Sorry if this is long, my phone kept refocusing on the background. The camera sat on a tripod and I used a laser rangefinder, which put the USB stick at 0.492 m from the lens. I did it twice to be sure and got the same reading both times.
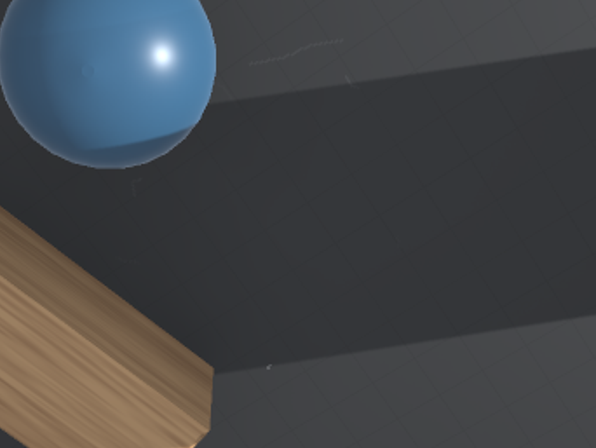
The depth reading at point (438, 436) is 0.199 m.
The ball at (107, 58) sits 0.123 m from the camera.
